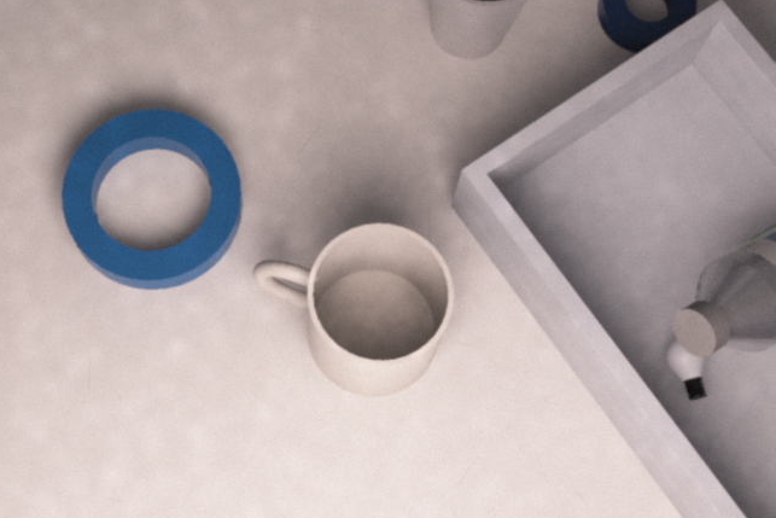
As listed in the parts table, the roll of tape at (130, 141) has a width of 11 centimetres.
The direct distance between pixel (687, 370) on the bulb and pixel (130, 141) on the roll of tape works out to 36.4 centimetres.
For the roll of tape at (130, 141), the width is 11 centimetres.
